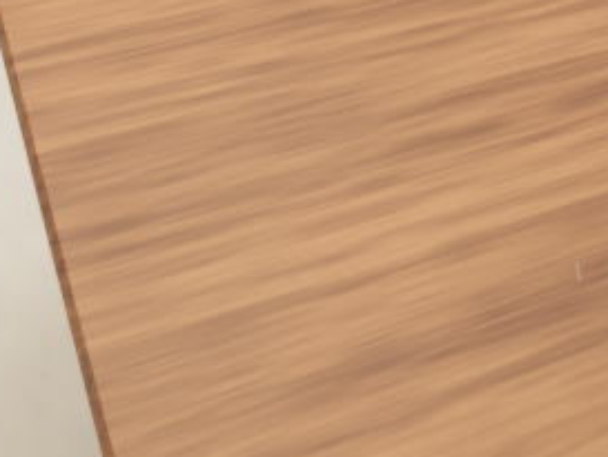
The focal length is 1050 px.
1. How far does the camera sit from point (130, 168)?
around 21.1 centimetres
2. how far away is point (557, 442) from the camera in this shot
around 18.7 centimetres
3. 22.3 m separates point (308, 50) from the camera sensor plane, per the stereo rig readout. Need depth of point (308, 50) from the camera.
It looks closer to 22.3 centimetres, so I'd double-check that 22.3 m.
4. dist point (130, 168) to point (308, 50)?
around 4.4 centimetres
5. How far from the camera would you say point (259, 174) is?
around 21 centimetres
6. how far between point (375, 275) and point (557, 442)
around 4.6 centimetres
